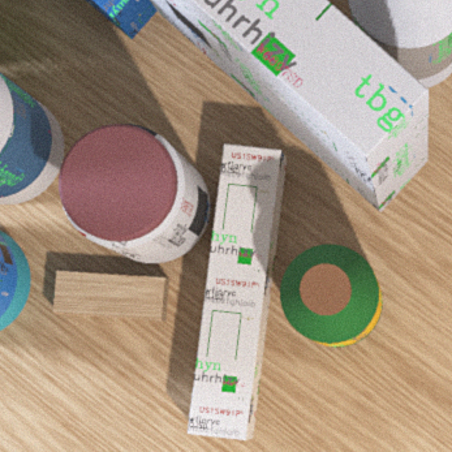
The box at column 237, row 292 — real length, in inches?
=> about 7.4 in
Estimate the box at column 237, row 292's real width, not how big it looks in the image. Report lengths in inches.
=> about 1.6 in
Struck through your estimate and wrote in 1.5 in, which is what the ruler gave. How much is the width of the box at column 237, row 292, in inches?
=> 1.5 in
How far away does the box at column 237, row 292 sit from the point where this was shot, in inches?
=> about 42.3 in
